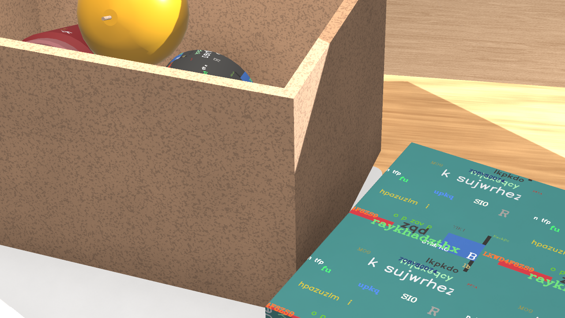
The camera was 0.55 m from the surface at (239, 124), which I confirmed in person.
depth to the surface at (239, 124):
0.55 m
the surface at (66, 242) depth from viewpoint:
0.638 m
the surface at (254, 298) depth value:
0.612 m
